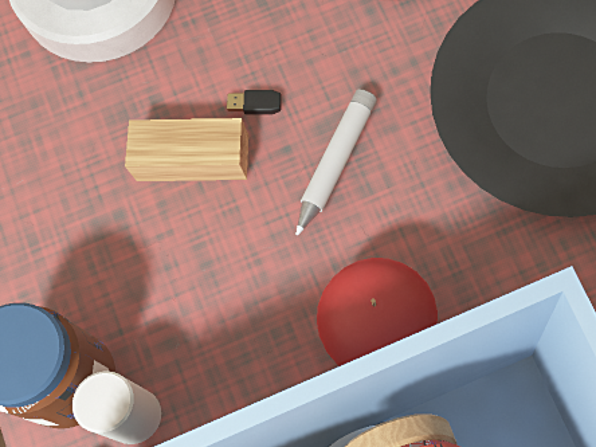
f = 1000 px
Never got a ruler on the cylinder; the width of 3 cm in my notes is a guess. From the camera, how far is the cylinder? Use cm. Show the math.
True size ≈ 3.4 cm
Edges: (103, 435), (130, 381)
Size in pixels = √((130 - 103)² + (435 - 381)²) = 60 px
Depth = focal length · true size / size in pixels = 1000 · 3.4 / 60 = 56.7 cm
